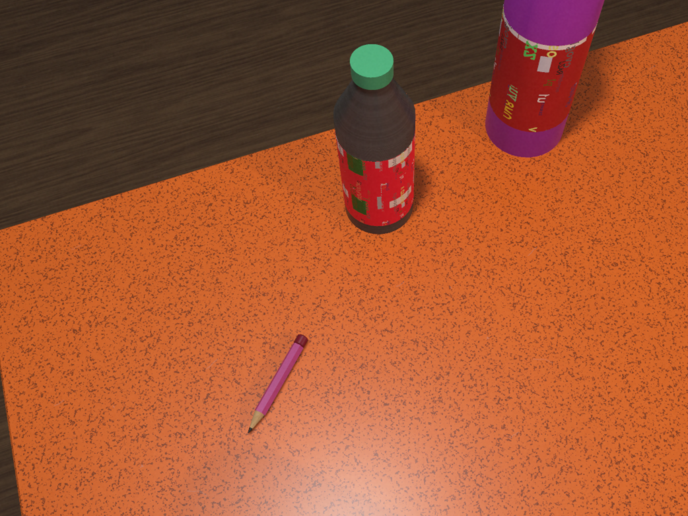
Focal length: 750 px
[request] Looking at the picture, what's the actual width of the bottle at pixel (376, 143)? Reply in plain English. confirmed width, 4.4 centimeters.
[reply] For the bottle at pixel (376, 143), the width is 4.4 centimeters.
